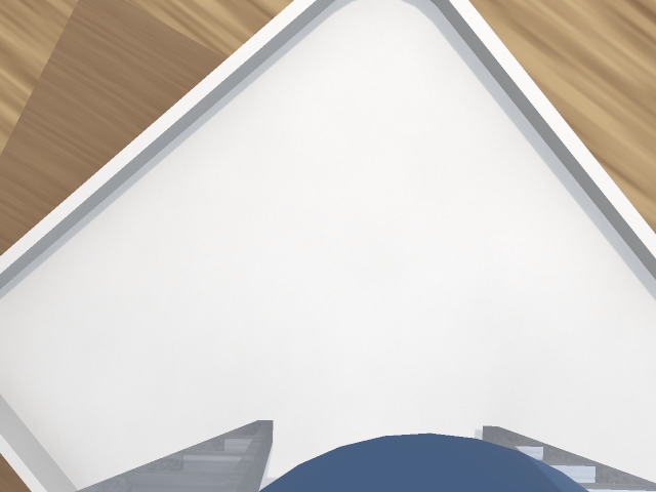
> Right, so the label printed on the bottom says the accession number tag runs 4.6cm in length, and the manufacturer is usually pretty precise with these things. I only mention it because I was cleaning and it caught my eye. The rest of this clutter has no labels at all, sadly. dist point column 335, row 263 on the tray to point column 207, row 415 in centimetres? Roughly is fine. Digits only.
6
